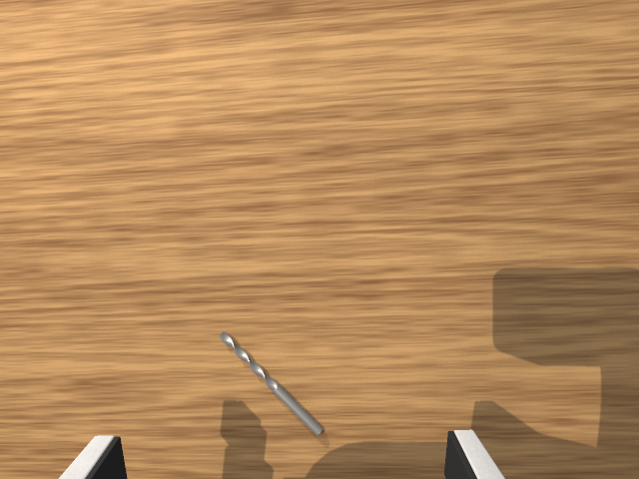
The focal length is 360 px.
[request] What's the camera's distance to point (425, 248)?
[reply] About 155 mm
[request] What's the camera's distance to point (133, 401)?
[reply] About 166 mm
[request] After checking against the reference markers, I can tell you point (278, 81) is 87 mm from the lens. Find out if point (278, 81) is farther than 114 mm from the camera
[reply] No
